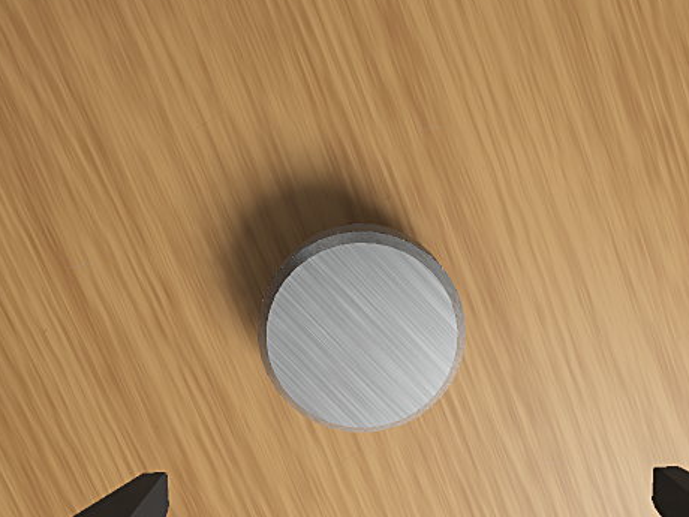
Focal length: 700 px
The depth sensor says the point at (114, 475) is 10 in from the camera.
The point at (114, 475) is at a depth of 10 in.
